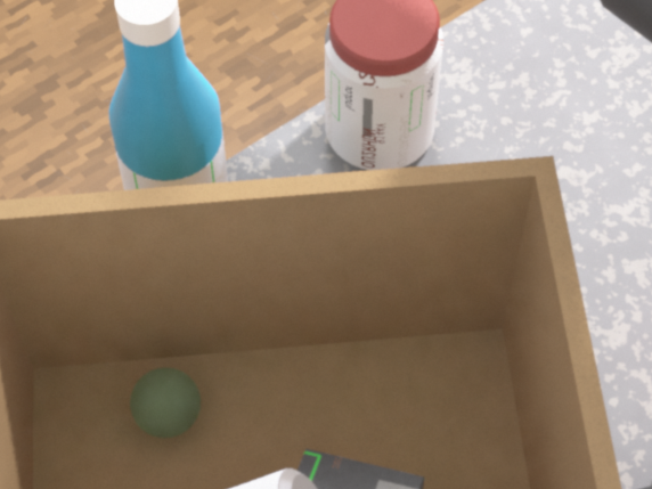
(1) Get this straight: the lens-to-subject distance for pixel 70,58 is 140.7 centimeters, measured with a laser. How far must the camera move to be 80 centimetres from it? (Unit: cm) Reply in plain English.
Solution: Going by the figure you gave, it's 60.7 centimetres.
